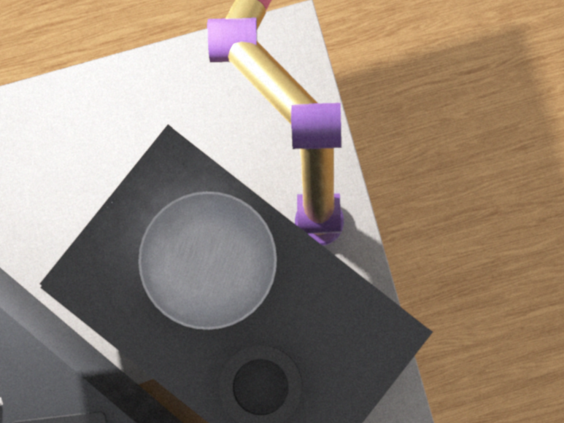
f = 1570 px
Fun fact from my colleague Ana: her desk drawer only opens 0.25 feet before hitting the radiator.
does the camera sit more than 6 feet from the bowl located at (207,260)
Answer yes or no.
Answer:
yes
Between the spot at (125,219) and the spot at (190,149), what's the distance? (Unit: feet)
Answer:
Measured in 3D, the distance from the spot at (125,219) to the spot at (190,149) is 0.4 feet.
